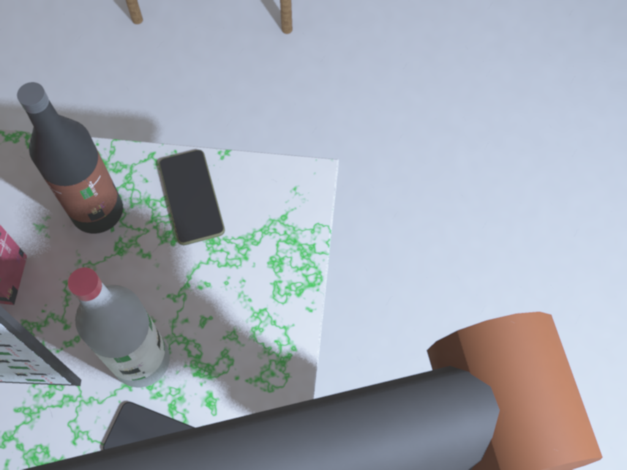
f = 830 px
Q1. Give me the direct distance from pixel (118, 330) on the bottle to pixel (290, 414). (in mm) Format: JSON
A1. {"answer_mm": 399}

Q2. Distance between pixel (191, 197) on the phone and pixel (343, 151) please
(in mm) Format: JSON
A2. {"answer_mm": 821}

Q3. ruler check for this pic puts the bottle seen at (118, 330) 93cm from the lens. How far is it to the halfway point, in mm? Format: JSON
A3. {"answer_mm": 465}

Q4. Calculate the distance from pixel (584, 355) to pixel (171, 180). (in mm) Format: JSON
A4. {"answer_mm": 1049}

